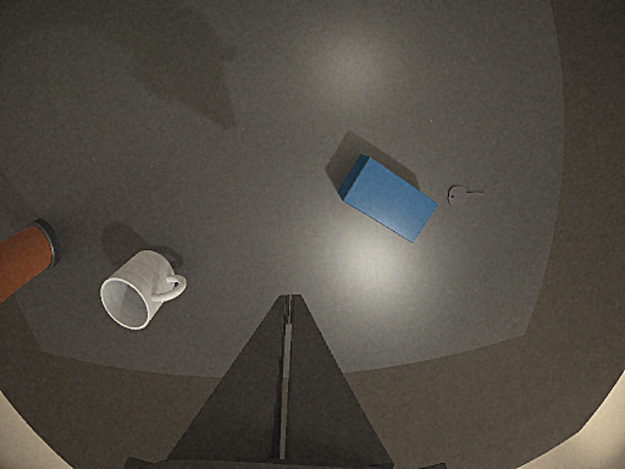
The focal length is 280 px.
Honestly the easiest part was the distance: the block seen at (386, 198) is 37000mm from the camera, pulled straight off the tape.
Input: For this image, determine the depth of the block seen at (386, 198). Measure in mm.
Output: I think there's been a mix-up: it looks like 290mm, not 37000mm.
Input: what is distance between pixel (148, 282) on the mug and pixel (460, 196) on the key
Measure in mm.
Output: 413mm
